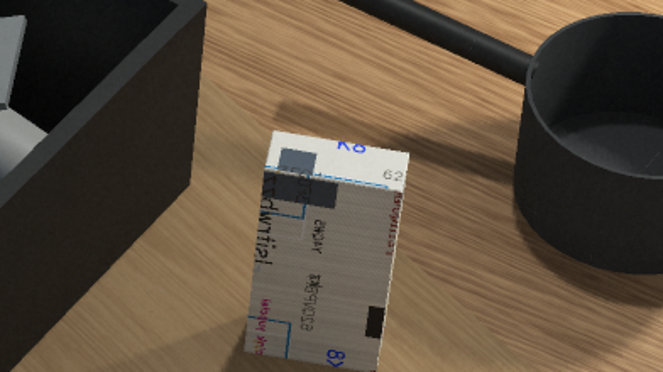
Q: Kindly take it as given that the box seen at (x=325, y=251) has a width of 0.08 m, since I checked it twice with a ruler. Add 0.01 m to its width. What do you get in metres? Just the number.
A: 0.09
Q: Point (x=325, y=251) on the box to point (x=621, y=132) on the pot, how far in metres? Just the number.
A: 0.31
